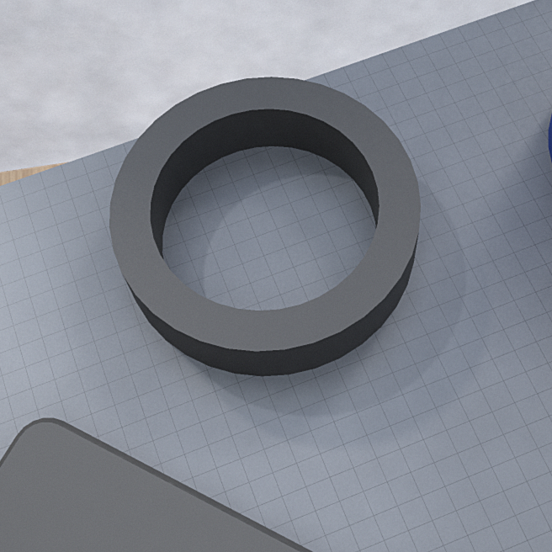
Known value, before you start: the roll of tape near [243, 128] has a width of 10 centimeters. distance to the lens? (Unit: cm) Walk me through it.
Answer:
Physical size ≈ 10.0 cm (your figure)
Endpoints: (109, 214), (417, 238)
Size in the image = √((417 − 109)² + (238 − 214)²) = 309 px
Focal length ≈ 950 px
Depth = focal length × physical size / size in the image = 950 × 10.0 / 309 = 30.7 cm
